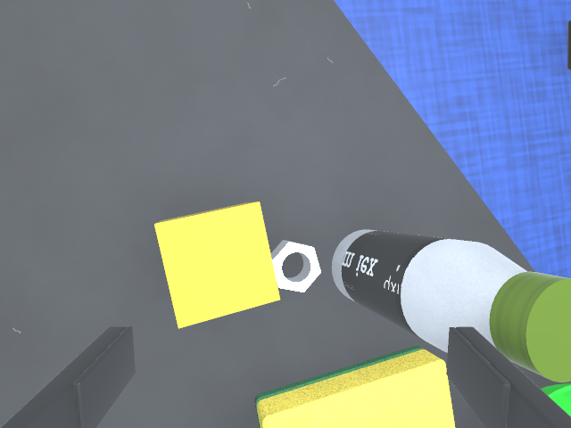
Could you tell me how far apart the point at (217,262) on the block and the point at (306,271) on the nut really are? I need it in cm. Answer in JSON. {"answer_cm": 6.6}
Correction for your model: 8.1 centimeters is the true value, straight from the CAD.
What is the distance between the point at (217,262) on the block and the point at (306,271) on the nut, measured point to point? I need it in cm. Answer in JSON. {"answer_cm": 8.1}
